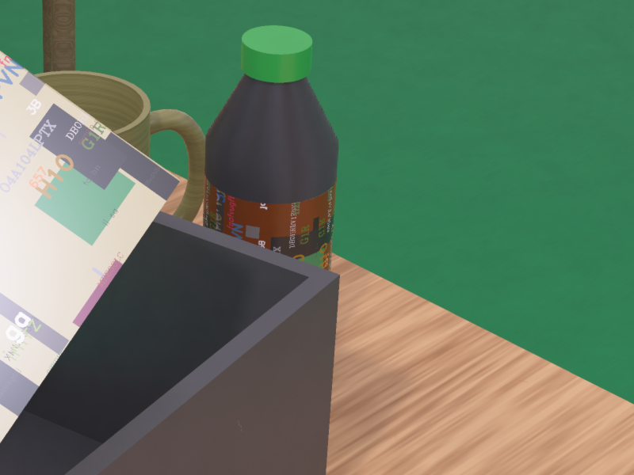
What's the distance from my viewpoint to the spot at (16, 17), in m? 3.091
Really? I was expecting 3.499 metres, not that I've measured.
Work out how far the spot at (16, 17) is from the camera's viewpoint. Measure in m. 3.091
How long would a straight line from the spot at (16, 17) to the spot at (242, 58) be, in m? 2.338
